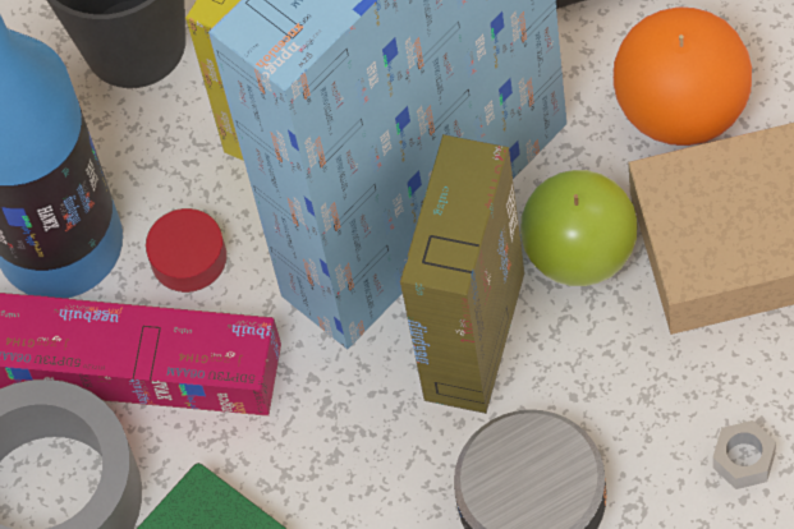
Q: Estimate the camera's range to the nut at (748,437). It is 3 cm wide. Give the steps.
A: Physical span ≈ 3.0 cm, as given
Endpoints: (716, 446), (771, 462)
Apparent span = √((771 − 716)² + (462 − 446)²) = 57 px
Focal length ≈ 3550 px
Depth = focal length × physical span ÷ apparent span = 3550 × 3.0 ÷ 57 = 186.8 cm
